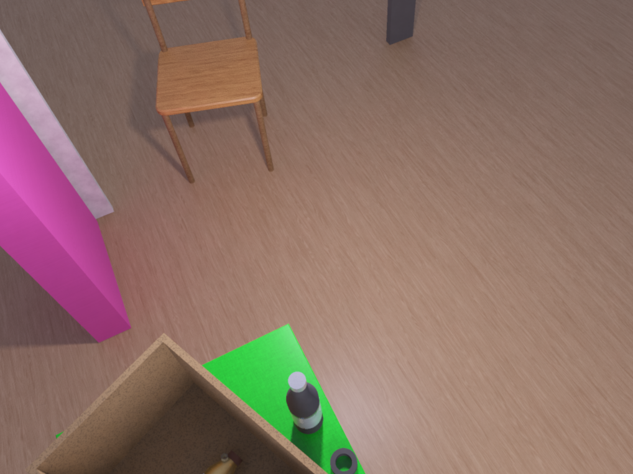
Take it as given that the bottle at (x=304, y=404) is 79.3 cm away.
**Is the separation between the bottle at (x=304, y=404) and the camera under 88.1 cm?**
Yes.

